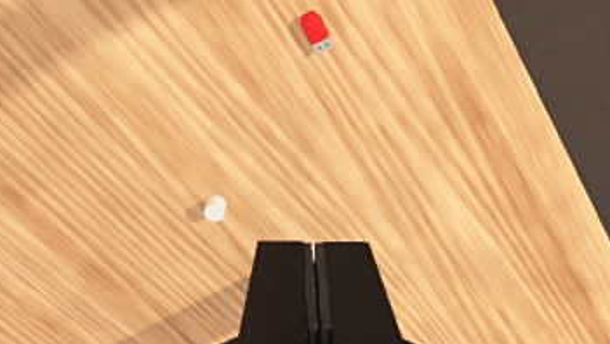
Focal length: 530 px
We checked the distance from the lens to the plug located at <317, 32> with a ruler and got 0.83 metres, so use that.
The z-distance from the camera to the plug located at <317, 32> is 0.83 metres.
